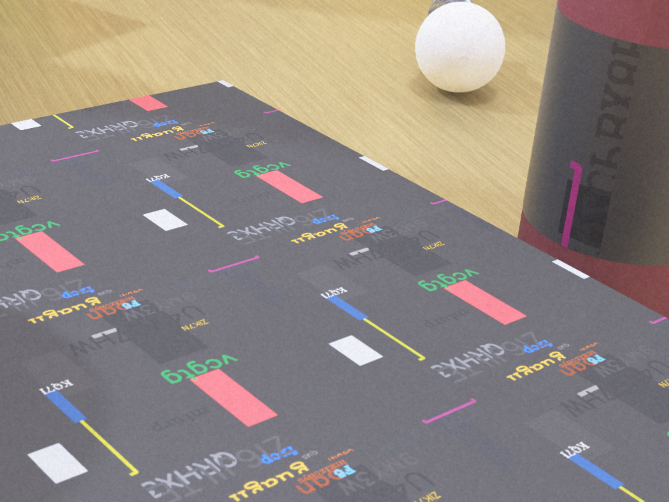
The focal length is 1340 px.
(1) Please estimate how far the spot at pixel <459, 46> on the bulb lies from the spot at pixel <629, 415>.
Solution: 200 mm
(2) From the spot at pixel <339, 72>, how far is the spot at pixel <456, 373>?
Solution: 212 mm
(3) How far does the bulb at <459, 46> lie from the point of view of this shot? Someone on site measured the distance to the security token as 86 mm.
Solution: 414 mm
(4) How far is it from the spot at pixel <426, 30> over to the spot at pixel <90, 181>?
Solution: 154 mm
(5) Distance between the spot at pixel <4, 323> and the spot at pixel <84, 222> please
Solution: 44 mm
